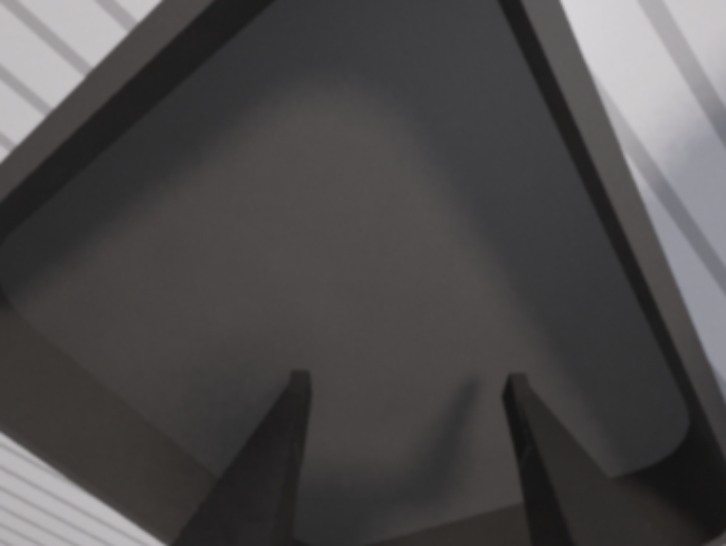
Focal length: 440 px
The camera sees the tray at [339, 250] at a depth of 135 millimetres.
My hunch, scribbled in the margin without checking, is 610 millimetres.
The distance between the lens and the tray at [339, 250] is 135 millimetres.
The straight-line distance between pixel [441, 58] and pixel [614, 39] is 40 millimetres.
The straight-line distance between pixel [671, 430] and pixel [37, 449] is 219 millimetres.
